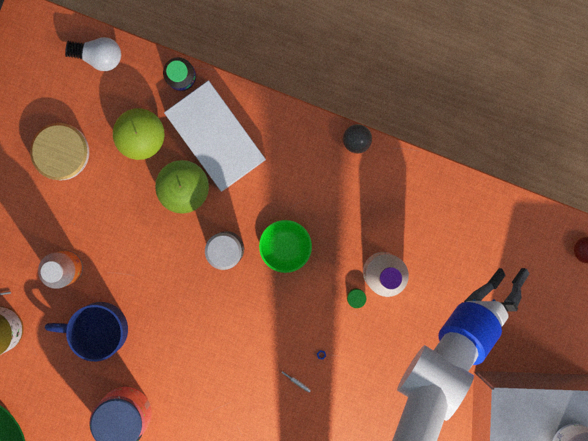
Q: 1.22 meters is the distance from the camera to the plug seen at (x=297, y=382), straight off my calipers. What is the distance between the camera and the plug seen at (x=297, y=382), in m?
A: 1.22 meters, going by the figure you gave.
